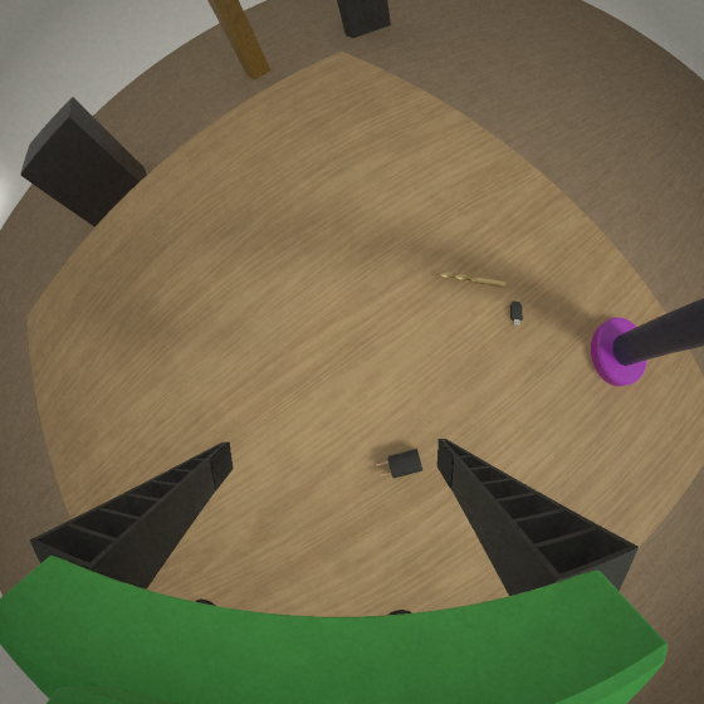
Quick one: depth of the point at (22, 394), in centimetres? Roughly 153.3 centimetres
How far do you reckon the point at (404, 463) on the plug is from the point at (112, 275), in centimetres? Roughly 62.9 centimetres
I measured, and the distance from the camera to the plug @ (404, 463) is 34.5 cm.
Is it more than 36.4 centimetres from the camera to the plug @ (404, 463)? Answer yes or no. No
